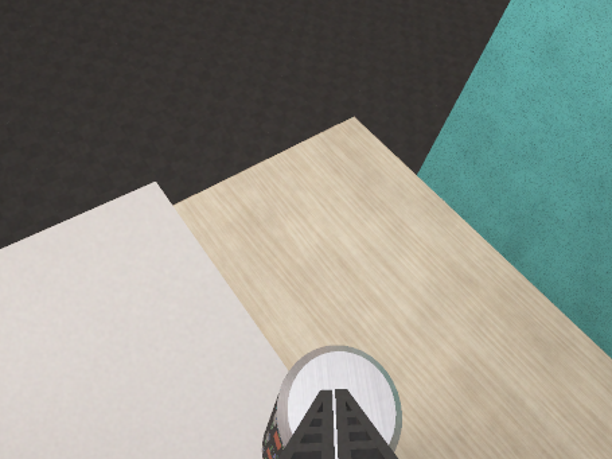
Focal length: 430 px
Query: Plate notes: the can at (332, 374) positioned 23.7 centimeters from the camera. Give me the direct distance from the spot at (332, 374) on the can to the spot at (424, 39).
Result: 261.9 centimeters.
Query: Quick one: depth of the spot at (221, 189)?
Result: 49.6 centimeters.
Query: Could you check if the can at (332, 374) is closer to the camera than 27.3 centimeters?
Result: Yes.
